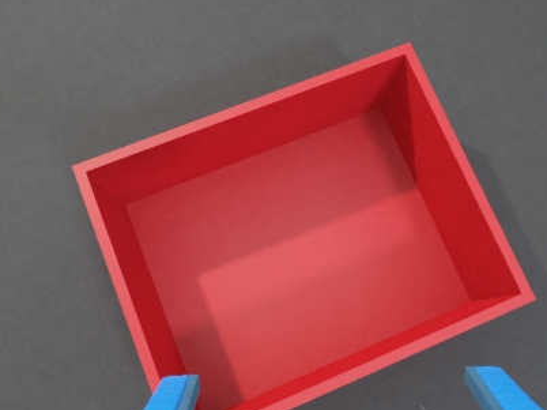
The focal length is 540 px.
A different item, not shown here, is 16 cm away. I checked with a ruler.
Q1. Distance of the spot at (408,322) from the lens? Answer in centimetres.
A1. 39

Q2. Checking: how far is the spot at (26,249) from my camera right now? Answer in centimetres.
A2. 41

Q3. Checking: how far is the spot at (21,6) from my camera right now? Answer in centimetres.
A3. 45

